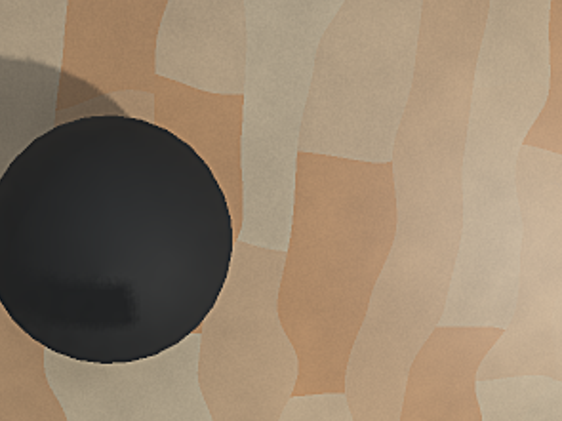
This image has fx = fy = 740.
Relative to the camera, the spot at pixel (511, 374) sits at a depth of 27.1 centimetres.
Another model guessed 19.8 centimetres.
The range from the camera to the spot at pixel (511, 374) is 27.1 centimetres.
